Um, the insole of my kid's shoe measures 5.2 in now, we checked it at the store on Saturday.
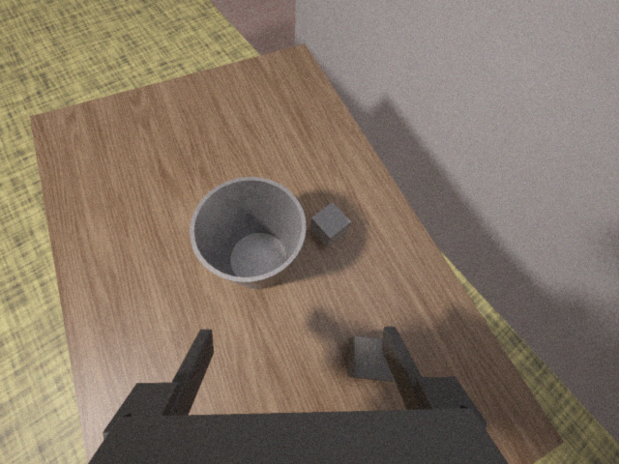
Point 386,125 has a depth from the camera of 32.4 in.
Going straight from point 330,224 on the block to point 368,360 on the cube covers 4.6 in.
